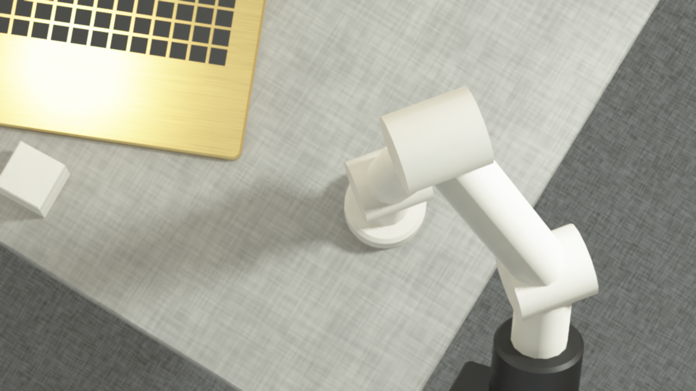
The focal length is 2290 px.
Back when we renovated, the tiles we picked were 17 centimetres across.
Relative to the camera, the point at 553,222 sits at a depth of 287 centimetres.
